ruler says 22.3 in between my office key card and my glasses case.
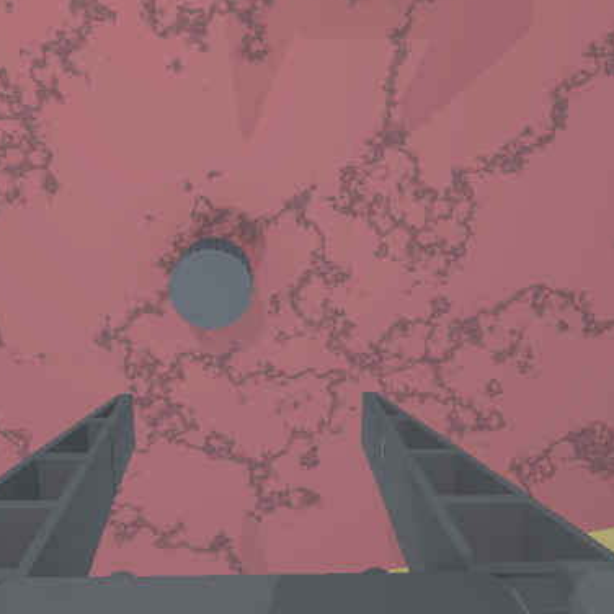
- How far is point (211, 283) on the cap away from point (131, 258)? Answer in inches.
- 2.1 in.
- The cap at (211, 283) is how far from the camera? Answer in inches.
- 9.6 in.
